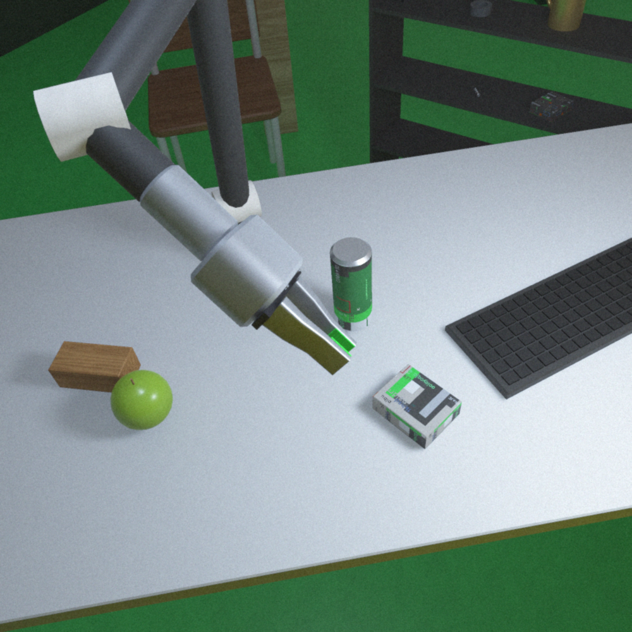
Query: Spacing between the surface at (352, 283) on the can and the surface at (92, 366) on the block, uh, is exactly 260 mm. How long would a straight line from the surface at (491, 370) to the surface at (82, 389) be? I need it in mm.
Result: Straight line: 397 millimeters.
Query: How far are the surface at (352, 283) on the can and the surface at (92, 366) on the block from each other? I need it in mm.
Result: It's 260 millimeters.
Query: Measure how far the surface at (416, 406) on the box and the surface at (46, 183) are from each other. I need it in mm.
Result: It comes to 1750 millimeters.
